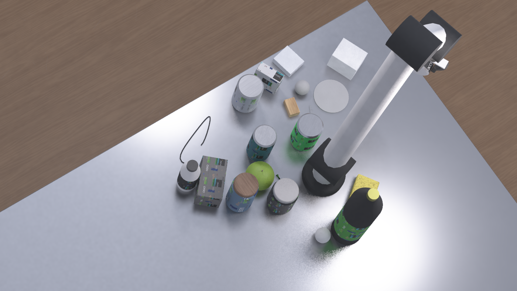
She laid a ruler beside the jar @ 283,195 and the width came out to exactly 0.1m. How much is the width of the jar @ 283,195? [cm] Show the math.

True size ~ 10.0 cm (as stated)
There's nothing to calculate: the width is 10.0 cm.
